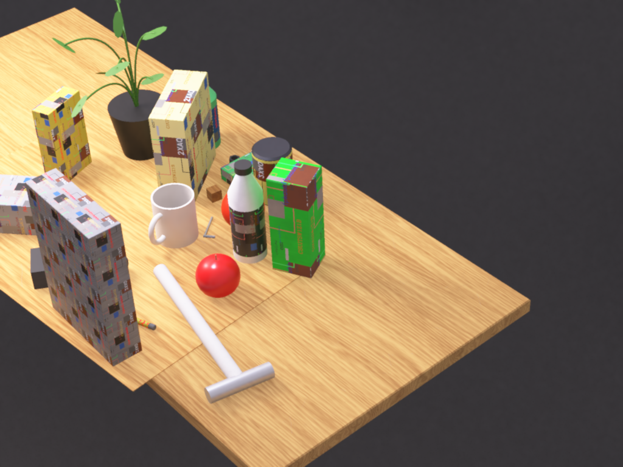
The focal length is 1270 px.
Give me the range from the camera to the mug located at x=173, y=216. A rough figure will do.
2.2 m.
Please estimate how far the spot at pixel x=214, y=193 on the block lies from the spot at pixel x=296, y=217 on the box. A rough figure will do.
0.3 m.
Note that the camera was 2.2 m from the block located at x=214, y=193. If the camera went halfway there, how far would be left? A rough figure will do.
1.1 m.
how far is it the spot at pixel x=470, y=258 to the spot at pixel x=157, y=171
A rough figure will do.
1.4 m.
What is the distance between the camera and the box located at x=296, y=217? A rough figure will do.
2 m.
